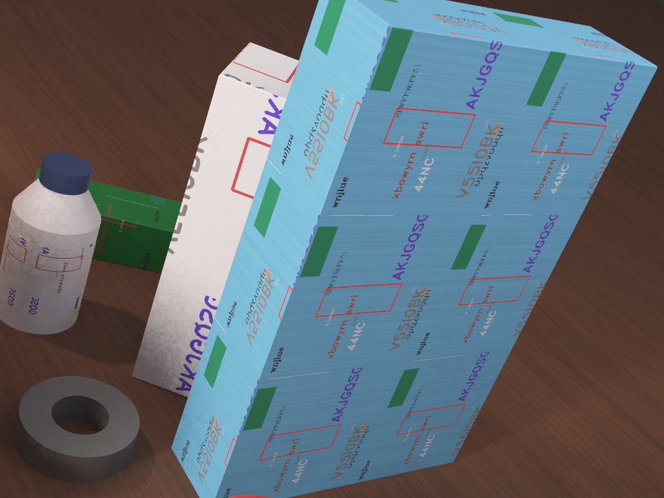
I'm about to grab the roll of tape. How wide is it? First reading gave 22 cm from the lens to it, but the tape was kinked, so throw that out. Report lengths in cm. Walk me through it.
Distance from the camera ≈ 52.4 cm
Edges: (16, 416), (134, 442)
Apparent size = sqrt((134 - 16)^2 + (442 - 416)^2) = 121 px
Focal length ≈ 960 px
True size = distance from the camera * apparent size / focal length = 52.4 * 121 / 960 = 6.6 cm
